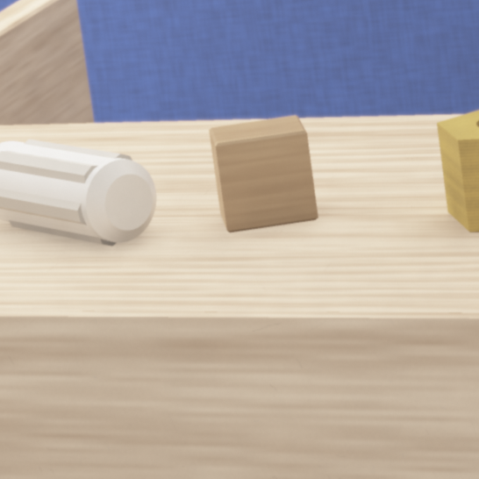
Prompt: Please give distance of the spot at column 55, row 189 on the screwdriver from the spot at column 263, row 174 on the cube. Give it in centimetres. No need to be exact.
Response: 5 centimetres

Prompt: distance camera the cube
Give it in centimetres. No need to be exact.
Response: 79 centimetres

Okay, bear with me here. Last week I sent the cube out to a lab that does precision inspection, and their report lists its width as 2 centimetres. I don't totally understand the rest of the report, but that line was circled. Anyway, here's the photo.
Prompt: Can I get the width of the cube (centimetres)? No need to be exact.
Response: 2 centimetres

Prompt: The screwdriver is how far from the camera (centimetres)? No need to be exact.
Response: 75 centimetres

